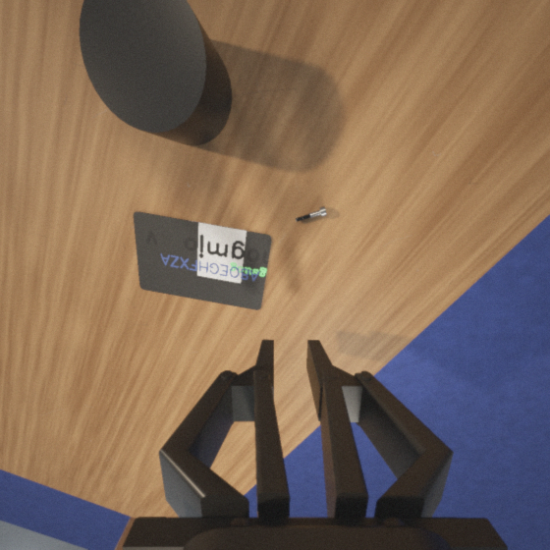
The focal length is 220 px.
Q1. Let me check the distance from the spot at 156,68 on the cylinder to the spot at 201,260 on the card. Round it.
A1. approx 9 cm

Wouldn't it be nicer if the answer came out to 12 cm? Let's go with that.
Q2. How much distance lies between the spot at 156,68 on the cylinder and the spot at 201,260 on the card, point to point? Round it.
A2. Close to 9 cm.

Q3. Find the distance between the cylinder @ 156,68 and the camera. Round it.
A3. 8 cm or so.

